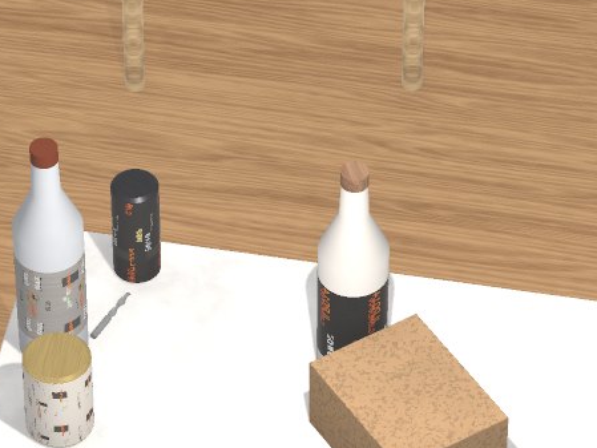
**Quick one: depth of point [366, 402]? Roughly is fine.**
4.8 metres

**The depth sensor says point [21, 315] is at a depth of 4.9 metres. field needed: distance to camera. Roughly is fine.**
4.9 metres

